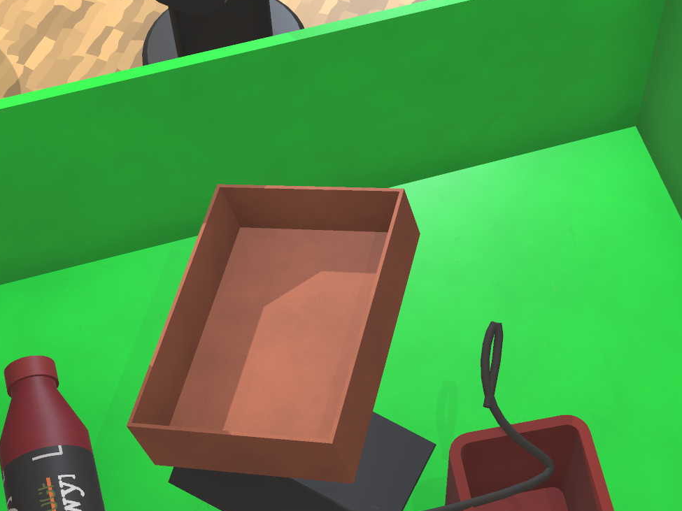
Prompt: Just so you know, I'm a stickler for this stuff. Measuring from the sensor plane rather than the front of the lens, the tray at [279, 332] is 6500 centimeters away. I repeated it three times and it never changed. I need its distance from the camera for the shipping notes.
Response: About 78.2 centimeters, going by the photo. Is 6500 centimeters a typo?

